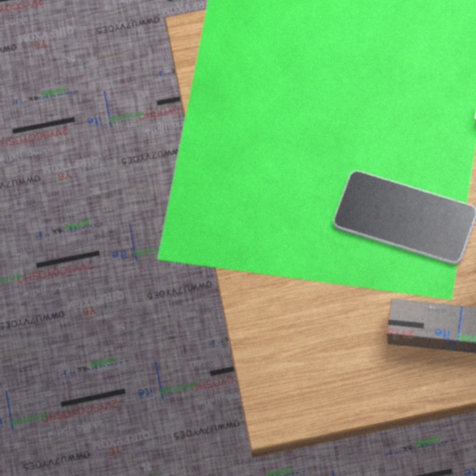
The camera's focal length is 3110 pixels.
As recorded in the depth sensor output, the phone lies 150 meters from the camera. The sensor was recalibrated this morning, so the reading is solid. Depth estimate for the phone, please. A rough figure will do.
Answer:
150 meters can't be right. It looks like about 3.6 meters.
